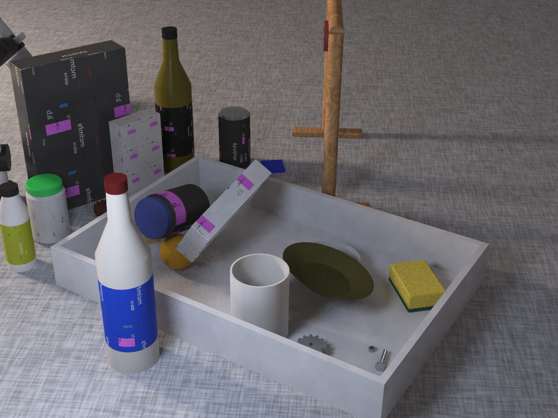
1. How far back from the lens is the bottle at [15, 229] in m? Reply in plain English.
1.349 m or so.
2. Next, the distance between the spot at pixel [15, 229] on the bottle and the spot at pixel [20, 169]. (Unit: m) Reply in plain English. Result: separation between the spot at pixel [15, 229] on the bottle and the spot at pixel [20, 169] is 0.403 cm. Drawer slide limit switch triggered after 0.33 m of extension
It looks closer to 0.403 m, so I'd double-check that 0.403 cm.
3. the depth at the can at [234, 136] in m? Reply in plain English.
The depth is 1.679 m.
